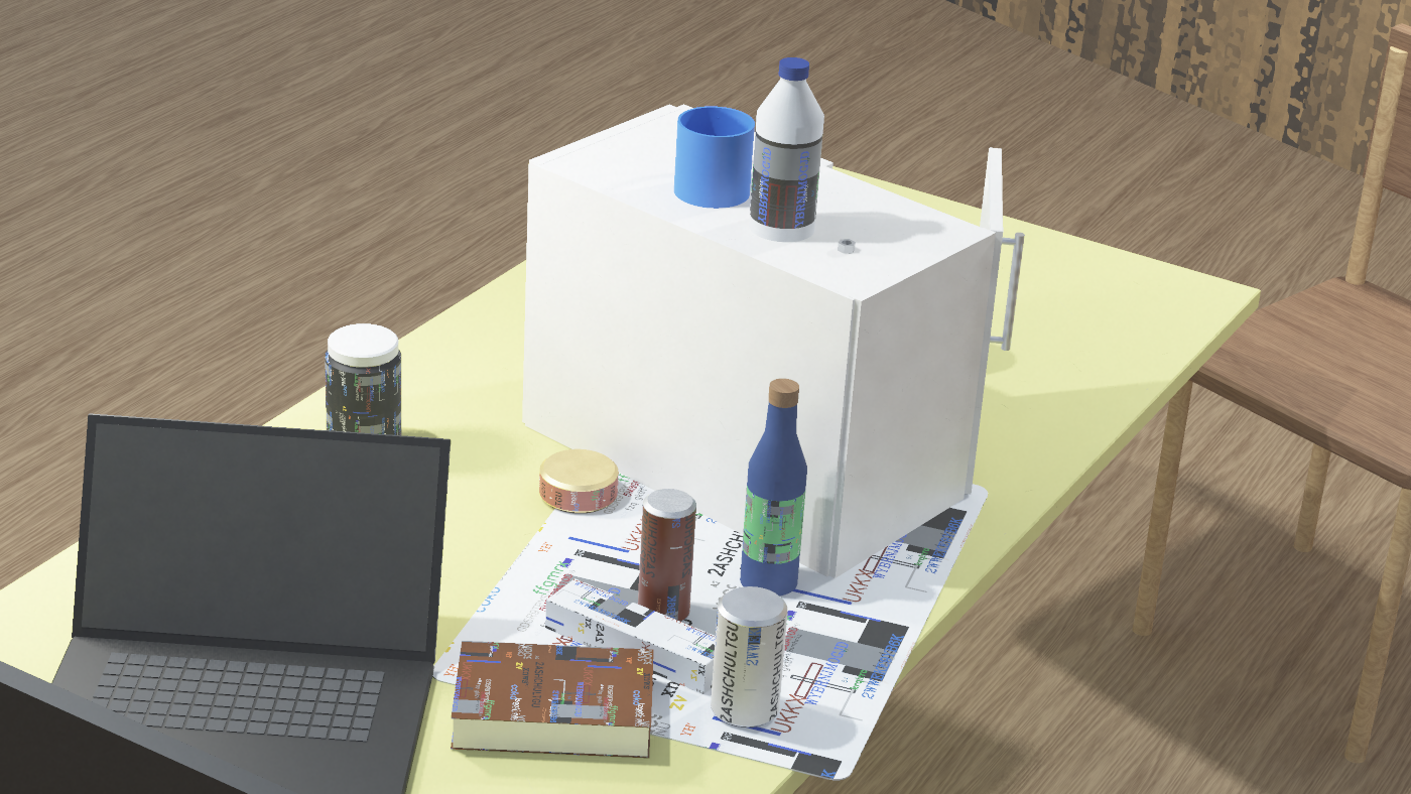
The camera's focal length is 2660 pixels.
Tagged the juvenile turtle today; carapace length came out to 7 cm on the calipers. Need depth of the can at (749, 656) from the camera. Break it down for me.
Actual span: about 13.5 cm
Edge pixels: (742, 727), (754, 586)
Span in the image = sqrt((754 - 742)^2 + (727 - 586)^2) = 142 px
Distance from the camera = focal length * actual span / span in the image = 2660 * 13.5 / 142 = 252.9 cm
